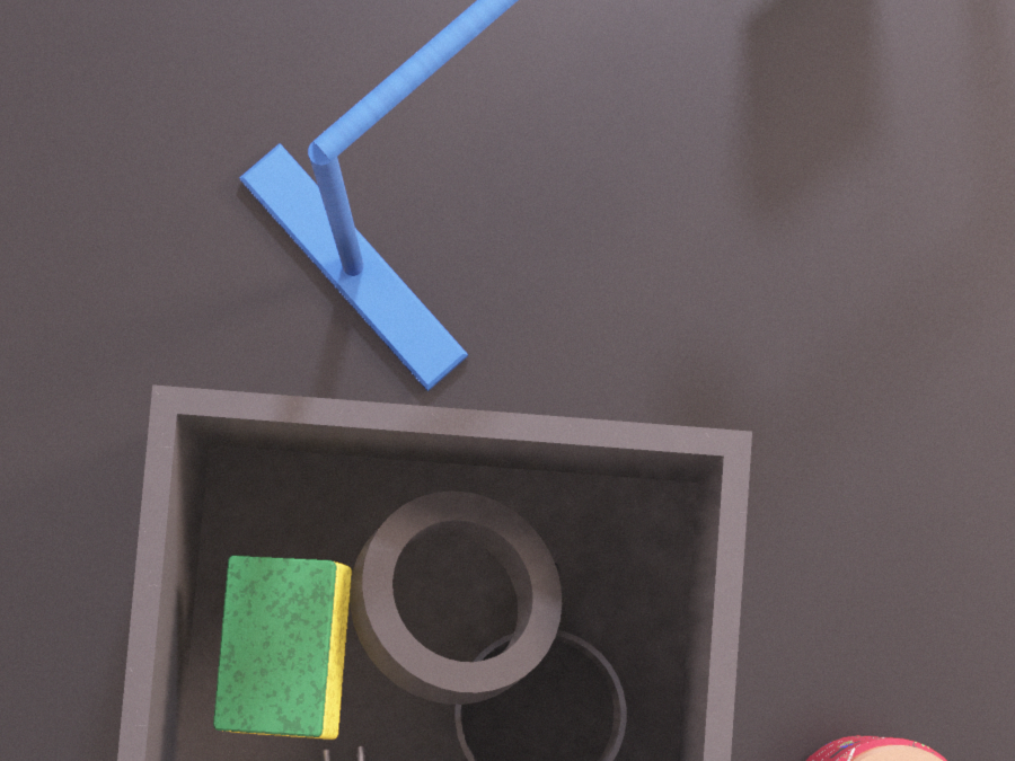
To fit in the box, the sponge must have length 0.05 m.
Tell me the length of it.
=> The true length of the sponge, not its pixel size, is 0.09 m.
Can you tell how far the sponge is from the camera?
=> Seen from the camera, the sponge lies at a depth of 1.41 m.
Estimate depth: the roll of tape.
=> The distance between the lens and the roll of tape is 1.45 m.
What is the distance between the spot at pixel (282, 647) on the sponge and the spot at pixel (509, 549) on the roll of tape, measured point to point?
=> The vector from the spot at pixel (282, 647) on the sponge to the spot at pixel (509, 549) on the roll of tape has a length of 0.13 m.
